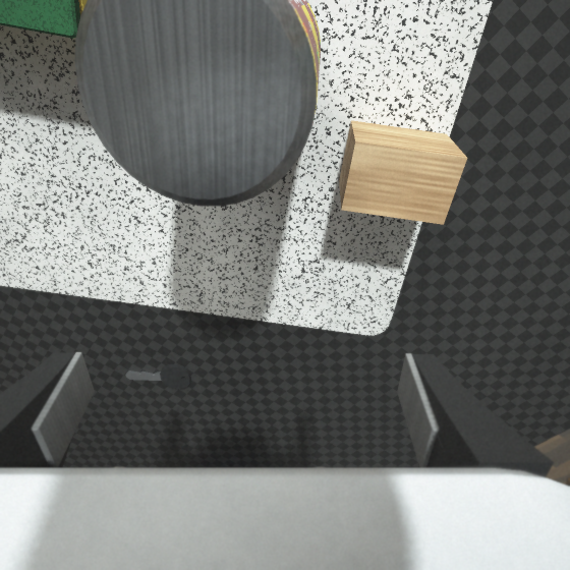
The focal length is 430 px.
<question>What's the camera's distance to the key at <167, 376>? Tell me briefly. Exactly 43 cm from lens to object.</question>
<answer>43 cm.</answer>
